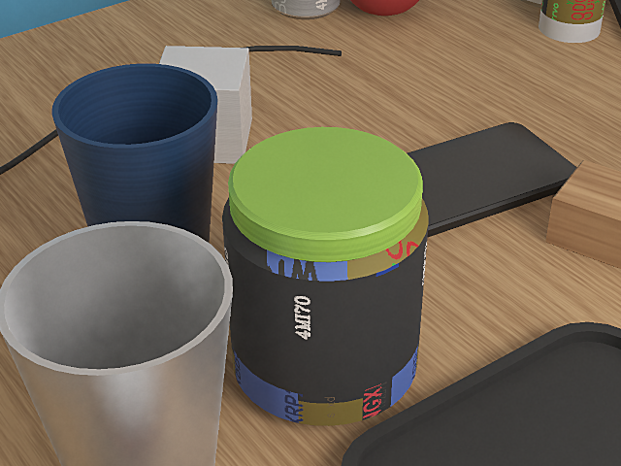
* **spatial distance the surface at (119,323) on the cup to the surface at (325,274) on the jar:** 0.096 m
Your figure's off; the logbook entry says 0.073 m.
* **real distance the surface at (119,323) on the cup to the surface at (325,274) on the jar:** 0.073 m
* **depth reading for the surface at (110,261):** 0.332 m
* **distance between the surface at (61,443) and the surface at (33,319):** 0.038 m
